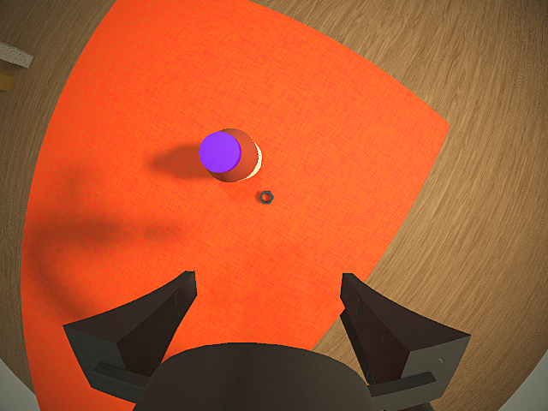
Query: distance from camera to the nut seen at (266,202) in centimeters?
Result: 31.1 cm.
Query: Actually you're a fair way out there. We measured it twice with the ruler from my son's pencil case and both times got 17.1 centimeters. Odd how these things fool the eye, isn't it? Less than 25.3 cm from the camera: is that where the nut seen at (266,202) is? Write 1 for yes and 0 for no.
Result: 1
